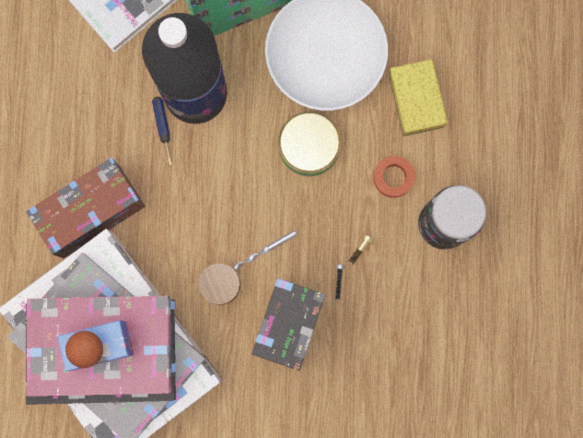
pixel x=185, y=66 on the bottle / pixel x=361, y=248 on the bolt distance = 1.2ft.
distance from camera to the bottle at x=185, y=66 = 4.2ft.
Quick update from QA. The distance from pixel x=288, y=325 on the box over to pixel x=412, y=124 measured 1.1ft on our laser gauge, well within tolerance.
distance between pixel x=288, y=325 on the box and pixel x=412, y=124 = 1.1ft.
